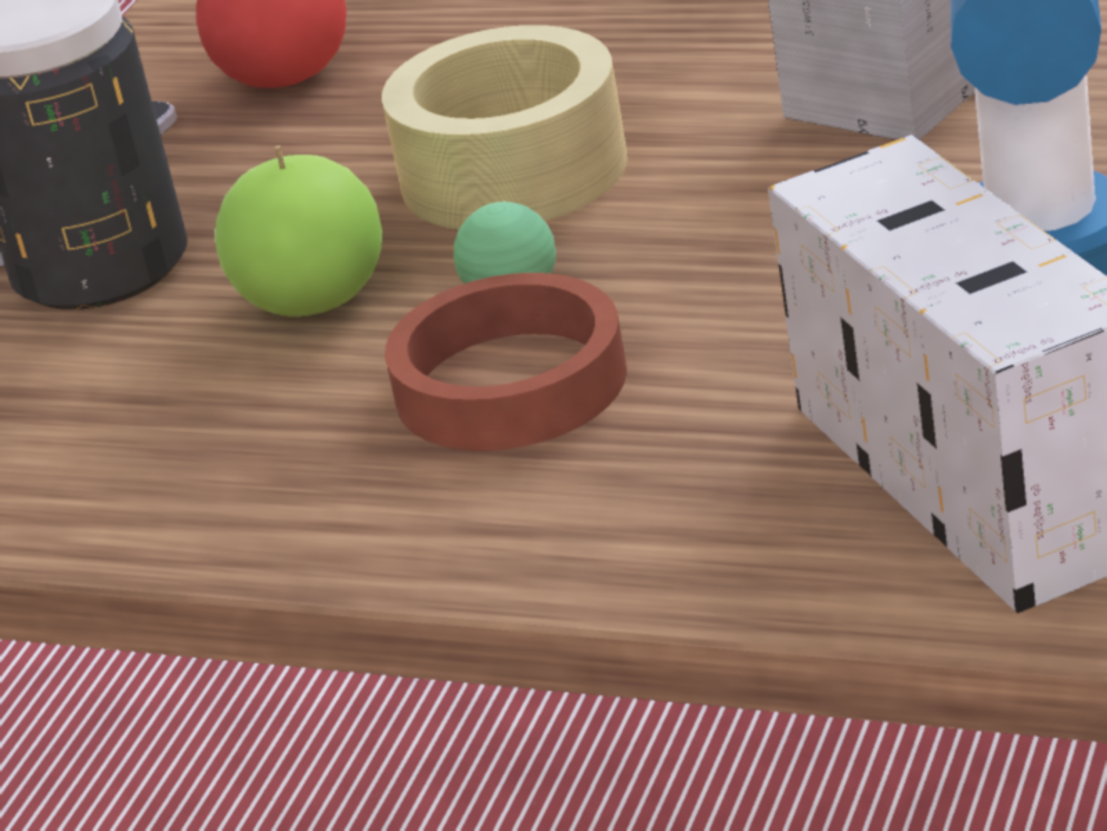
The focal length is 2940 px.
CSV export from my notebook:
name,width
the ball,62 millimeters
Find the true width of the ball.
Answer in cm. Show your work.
True span = 6.2 cm (given)
There's nothing to calculate: the width is 6.2 cm.
